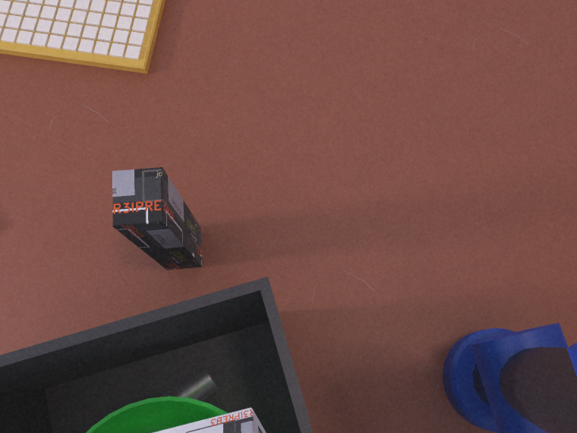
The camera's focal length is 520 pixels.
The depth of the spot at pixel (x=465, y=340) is 0.516 m.
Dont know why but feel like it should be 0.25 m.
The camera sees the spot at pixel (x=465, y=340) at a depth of 0.516 m.
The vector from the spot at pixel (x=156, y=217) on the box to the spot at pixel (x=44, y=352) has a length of 0.123 m.
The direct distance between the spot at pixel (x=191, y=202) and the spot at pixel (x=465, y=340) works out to 0.33 m.
